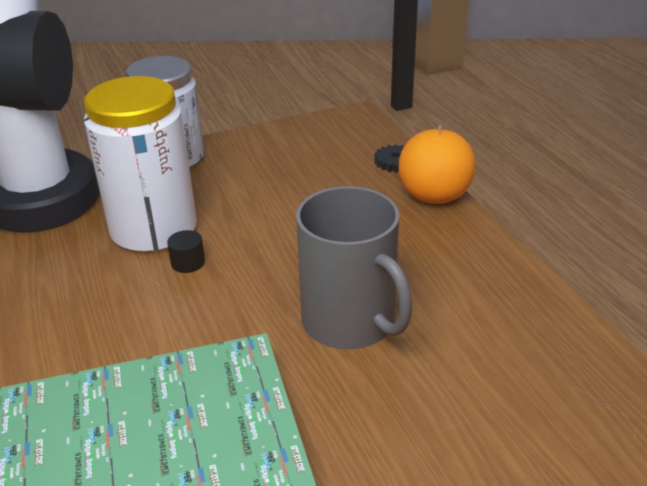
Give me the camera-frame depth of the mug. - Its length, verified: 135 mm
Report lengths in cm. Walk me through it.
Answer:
True span = 13.5 cm (your figure)
Edge pixels: (350, 186), (358, 348)
Apparent span = √((358 - 350)² + (348 - 186)²) = 162 px
Focal length ≈ 770 px
Depth = focal length · true span / apparent span = 770 · 13.5 / 162 = 64.2 cm
